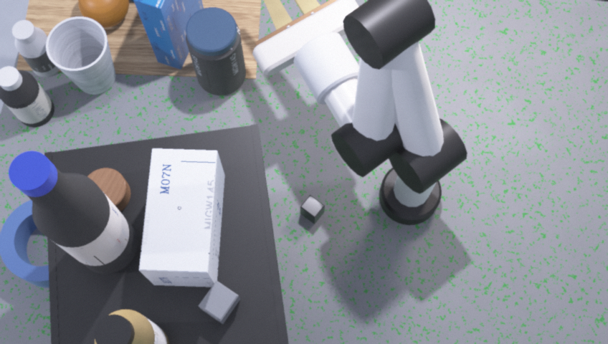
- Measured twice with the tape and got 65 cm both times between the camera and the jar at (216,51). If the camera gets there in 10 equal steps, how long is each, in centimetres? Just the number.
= 6.5
